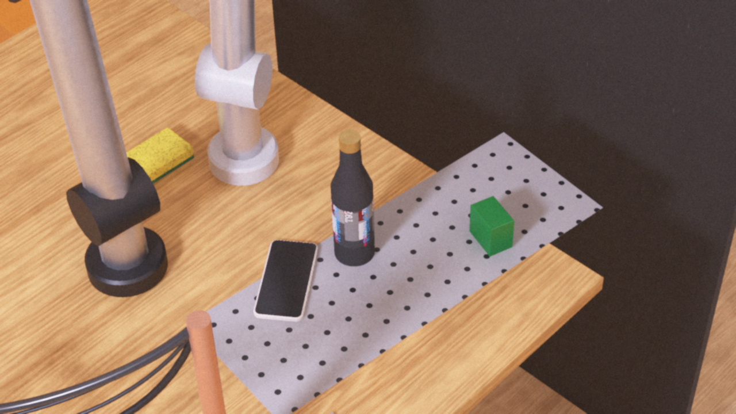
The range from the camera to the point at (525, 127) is 2.6 meters.
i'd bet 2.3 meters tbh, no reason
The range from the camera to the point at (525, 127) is 2.6 meters.
